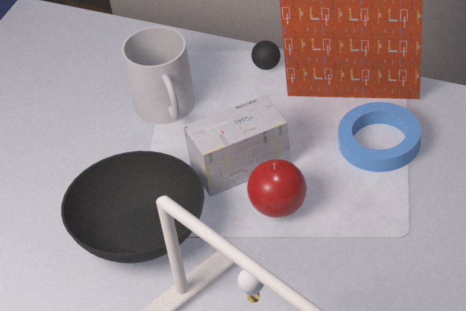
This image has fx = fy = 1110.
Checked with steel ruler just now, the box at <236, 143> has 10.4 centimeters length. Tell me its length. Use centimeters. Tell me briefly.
From what you told me, 10.4 centimeters.
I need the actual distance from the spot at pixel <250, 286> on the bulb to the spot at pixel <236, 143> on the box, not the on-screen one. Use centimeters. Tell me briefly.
22.9 centimeters
